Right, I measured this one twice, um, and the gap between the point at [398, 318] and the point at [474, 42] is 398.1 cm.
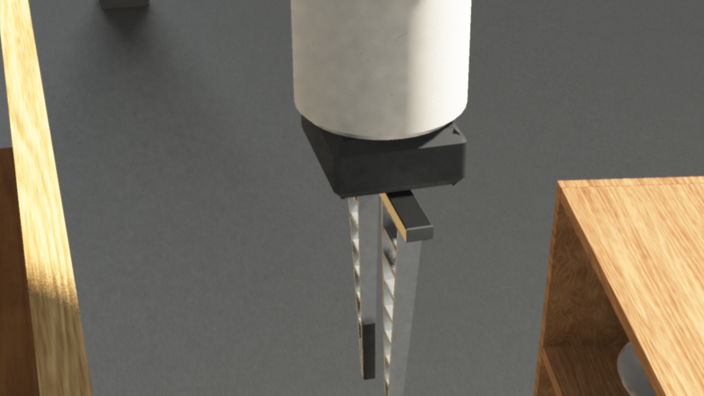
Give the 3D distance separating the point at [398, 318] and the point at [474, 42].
398.1 cm, as you mentioned.
